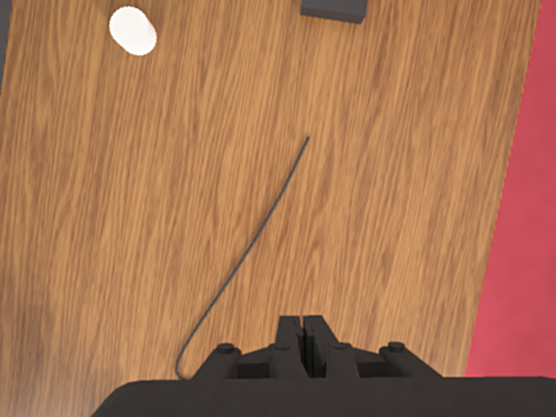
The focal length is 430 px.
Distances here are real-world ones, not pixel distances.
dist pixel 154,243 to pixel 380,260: 232 mm
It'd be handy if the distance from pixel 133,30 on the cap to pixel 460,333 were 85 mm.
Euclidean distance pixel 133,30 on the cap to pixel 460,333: 443 mm
